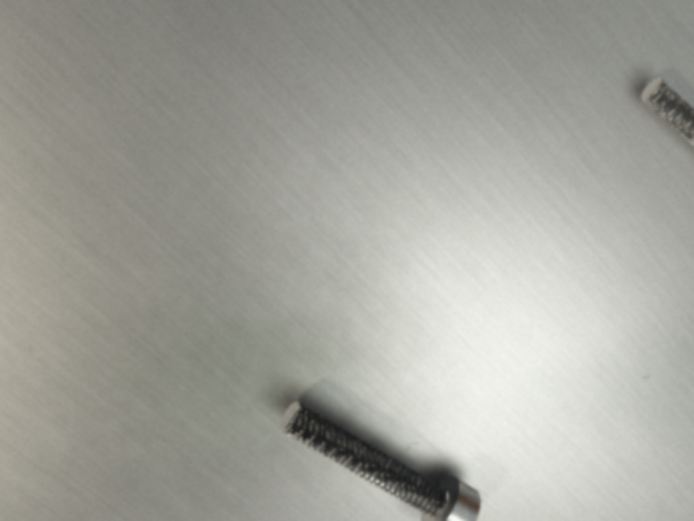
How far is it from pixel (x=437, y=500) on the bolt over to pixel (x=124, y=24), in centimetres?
10 cm.
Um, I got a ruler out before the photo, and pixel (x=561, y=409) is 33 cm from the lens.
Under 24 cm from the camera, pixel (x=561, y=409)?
No.
